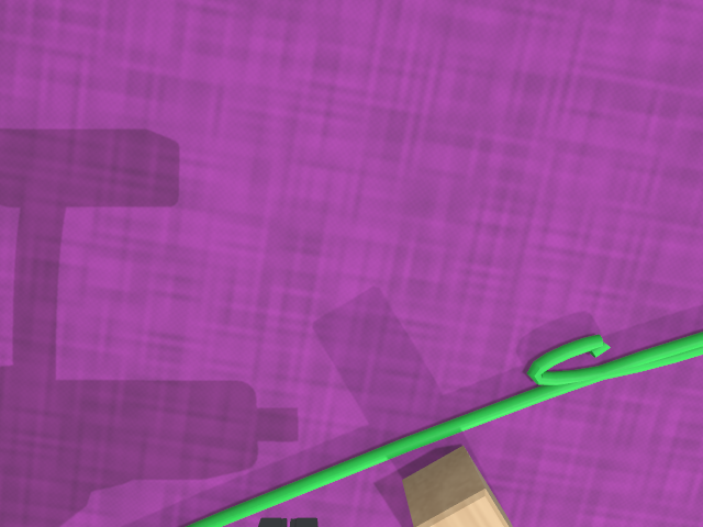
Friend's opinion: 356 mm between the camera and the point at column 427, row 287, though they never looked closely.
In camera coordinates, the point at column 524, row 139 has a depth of 209 mm.
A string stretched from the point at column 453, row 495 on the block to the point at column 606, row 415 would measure 77 mm.
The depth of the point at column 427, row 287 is 216 mm.
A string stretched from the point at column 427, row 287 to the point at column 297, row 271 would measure 52 mm.
